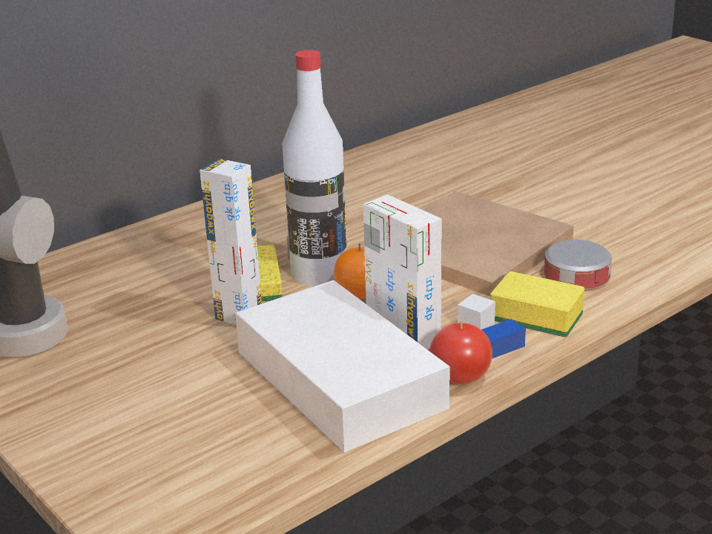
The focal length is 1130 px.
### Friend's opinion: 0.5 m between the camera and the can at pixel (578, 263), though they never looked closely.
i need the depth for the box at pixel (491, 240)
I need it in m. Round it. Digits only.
1.5

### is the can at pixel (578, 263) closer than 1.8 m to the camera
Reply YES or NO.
YES

